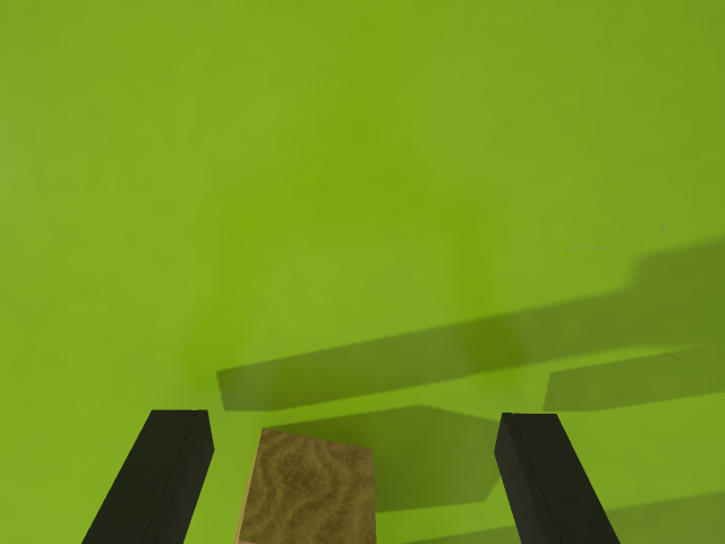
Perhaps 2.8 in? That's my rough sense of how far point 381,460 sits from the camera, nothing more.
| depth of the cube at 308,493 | 4.5 in. |
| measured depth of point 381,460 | 5.3 in. |
